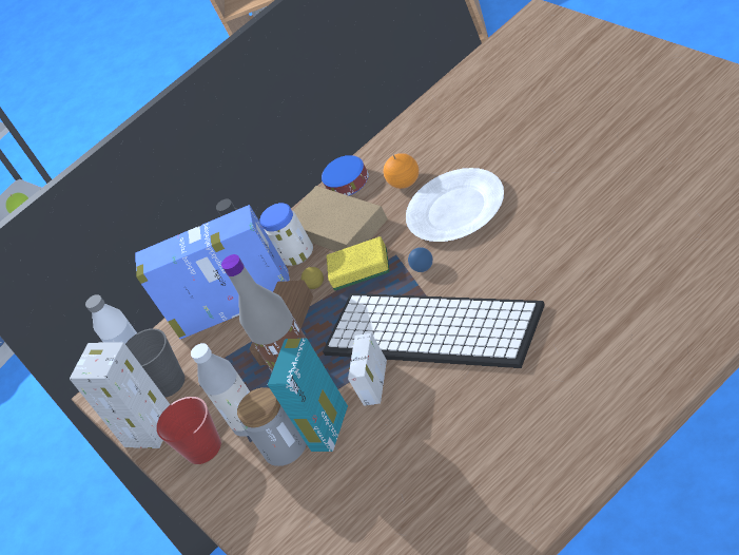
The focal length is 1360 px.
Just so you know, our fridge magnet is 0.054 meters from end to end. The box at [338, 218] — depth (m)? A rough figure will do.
2.5 meters.
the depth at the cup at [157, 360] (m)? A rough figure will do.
2.3 meters.
